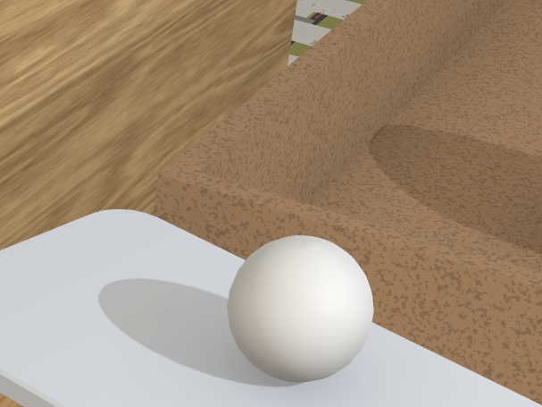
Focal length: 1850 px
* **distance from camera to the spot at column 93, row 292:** 0.579m
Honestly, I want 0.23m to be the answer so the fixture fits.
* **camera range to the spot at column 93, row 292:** 0.579m
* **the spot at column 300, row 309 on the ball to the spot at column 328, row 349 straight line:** 0.015m
